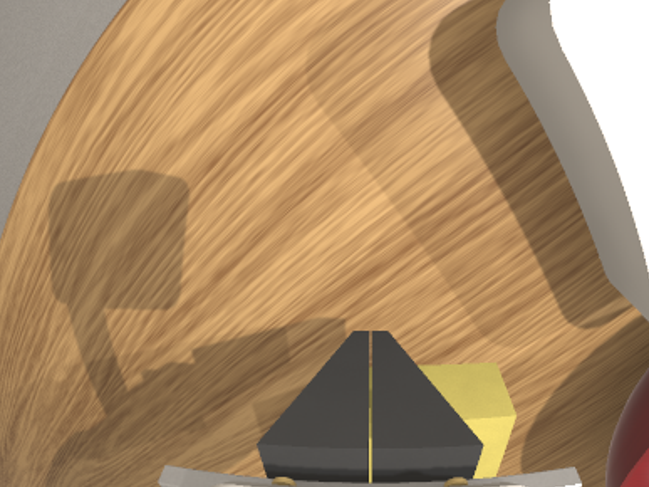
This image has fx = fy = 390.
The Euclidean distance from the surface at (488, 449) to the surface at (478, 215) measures 93 millimetres.
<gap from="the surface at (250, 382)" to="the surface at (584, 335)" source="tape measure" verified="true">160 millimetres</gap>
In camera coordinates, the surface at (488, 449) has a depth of 135 millimetres.
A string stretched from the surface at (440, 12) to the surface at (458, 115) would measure 36 millimetres.
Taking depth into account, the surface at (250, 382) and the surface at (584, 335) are 160 millimetres apart.
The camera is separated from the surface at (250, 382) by 176 millimetres.
